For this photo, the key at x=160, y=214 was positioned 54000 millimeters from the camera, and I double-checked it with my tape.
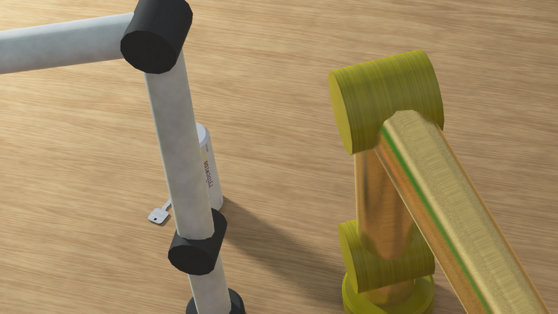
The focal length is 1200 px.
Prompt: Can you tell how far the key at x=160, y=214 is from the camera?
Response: I think there's been a mix-up: it looks like 1594 millimeters, not 54000 millimeters.

